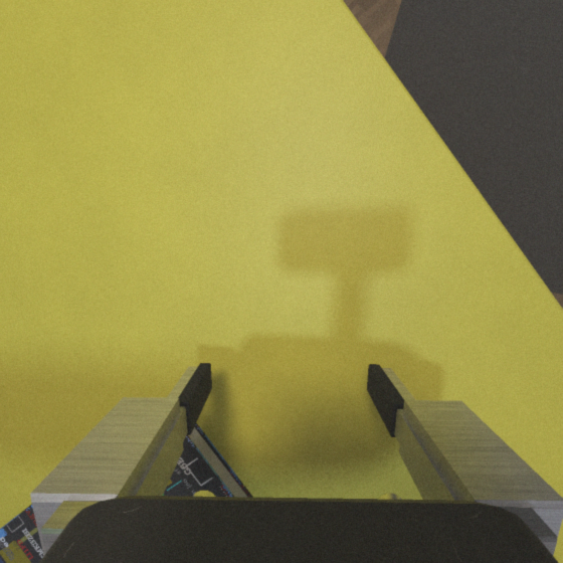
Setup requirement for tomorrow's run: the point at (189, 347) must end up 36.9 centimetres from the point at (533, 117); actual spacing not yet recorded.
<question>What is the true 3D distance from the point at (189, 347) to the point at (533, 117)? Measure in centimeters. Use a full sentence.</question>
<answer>As the crow flies, the point at (189, 347) to the point at (533, 117) is 48.9 centimetres.</answer>
